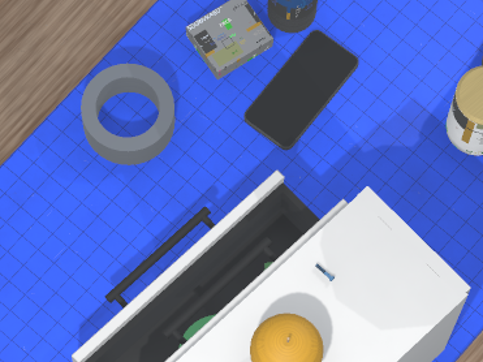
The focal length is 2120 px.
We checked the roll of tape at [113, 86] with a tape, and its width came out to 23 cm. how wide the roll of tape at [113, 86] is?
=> 23 cm.
